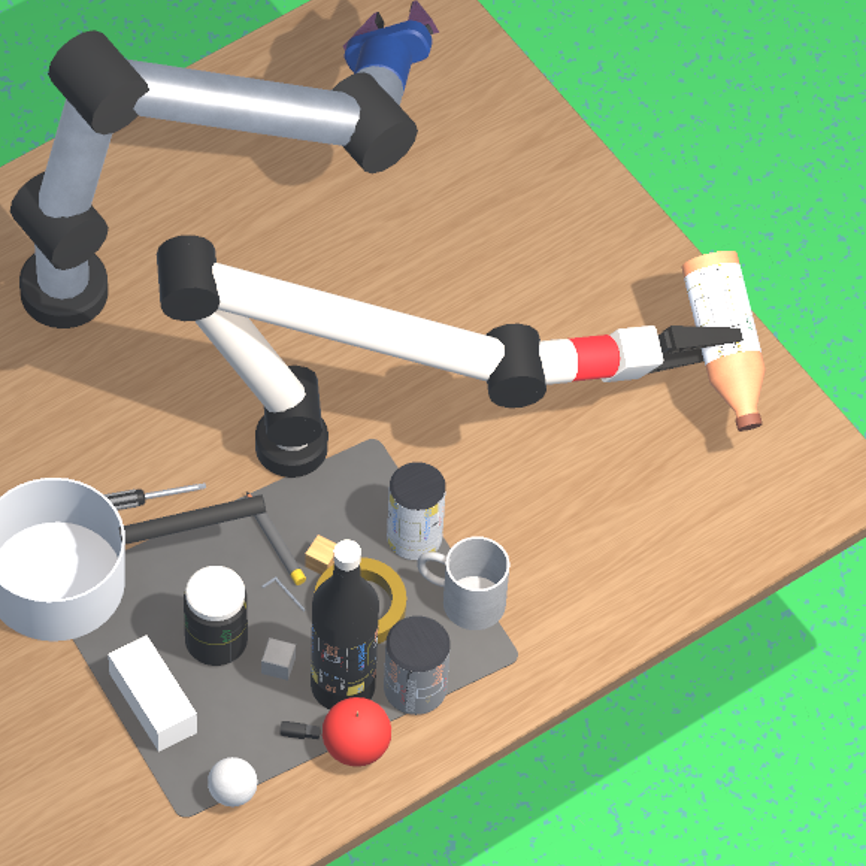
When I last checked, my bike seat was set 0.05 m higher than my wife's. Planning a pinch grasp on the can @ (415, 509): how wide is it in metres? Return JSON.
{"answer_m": 0.06}
